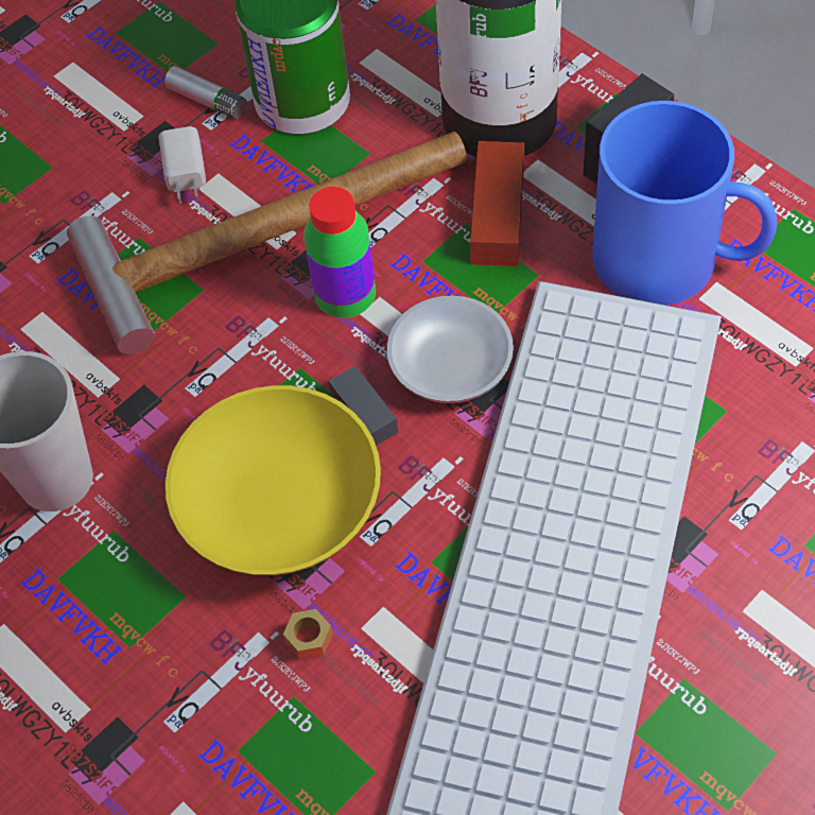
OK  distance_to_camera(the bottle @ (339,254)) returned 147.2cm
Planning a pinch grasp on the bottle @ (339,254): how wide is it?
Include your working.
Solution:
Distance = 147.2 cm (from the question)
Endpoints: (307, 256), (369, 247)
Apparent span = √((369 − 307)² + (256 − 247)²) = 63 px
Focal length ≈ 1590 px
Real span = distance × apparent span / focal length = 147.2 × 63 / 1590 = 5.8 cm
